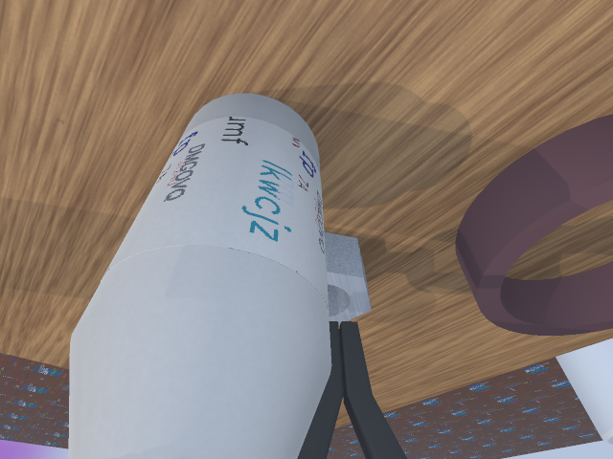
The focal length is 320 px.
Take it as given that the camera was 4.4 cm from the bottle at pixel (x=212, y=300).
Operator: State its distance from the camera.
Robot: 4.4 cm
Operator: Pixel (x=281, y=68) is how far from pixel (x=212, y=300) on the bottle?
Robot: 7.1 cm
